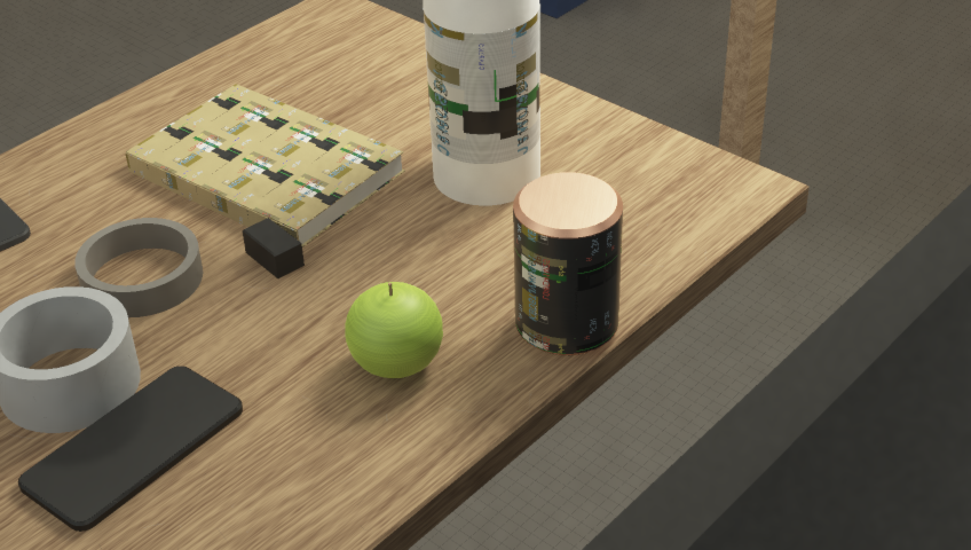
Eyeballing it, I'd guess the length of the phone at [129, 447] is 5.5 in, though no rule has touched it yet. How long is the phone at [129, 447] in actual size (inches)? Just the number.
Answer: 5.6
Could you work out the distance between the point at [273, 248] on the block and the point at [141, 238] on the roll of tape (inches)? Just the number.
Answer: 4.5
